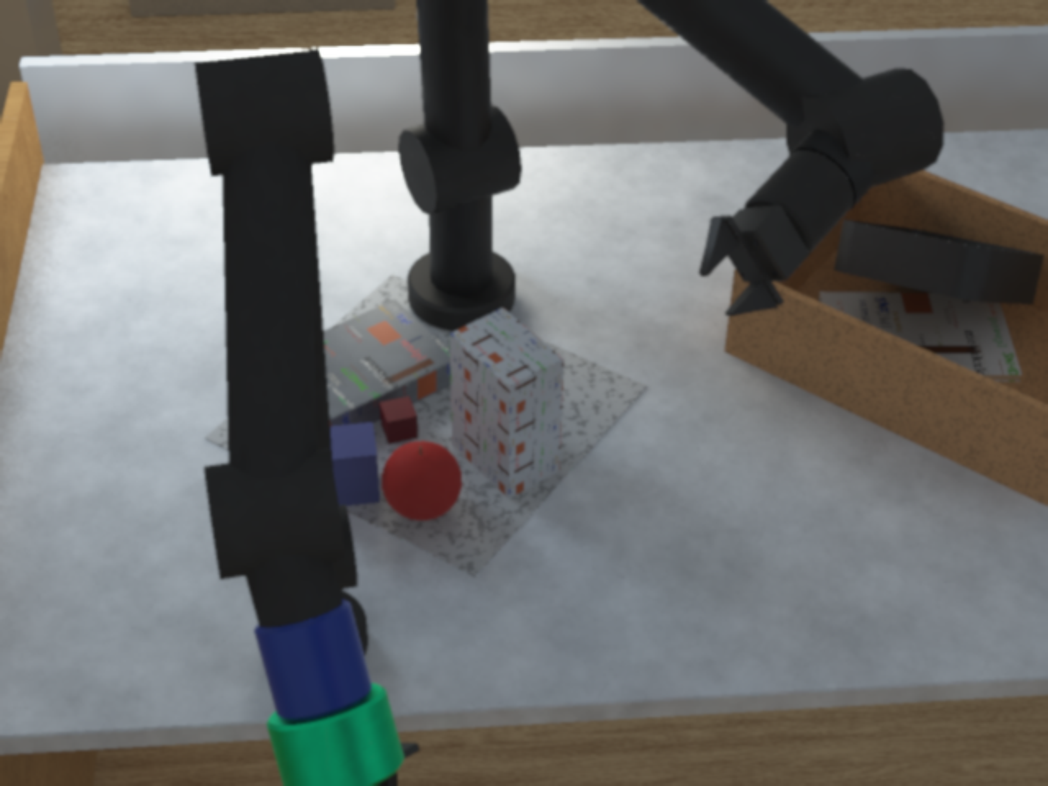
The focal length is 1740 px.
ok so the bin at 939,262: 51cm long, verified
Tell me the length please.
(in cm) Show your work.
Real span = 51.0 cm (as stated)
Answer: 51.0 cm
